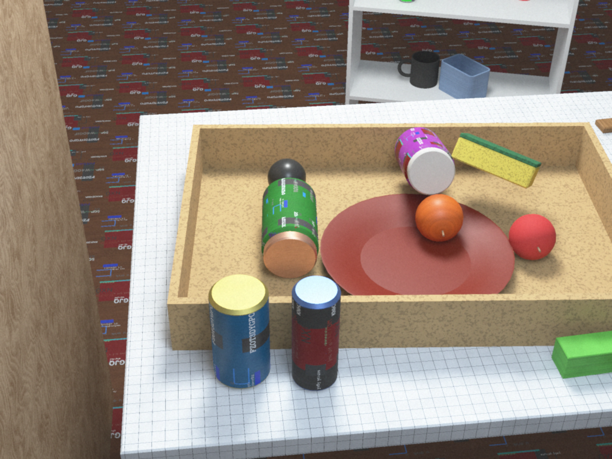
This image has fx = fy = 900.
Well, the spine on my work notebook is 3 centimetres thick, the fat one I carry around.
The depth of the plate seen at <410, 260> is 120.5 centimetres.
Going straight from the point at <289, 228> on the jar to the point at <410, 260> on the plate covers 17.6 centimetres.
